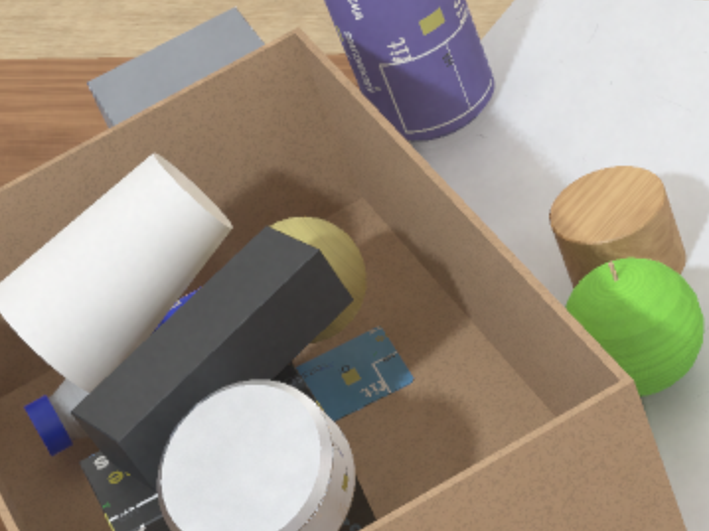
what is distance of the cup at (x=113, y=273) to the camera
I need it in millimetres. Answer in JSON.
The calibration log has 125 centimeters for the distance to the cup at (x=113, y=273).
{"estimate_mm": 1250}
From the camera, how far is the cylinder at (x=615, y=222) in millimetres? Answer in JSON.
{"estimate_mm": 1277}
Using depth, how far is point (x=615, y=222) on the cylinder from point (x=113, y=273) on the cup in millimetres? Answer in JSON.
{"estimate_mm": 251}
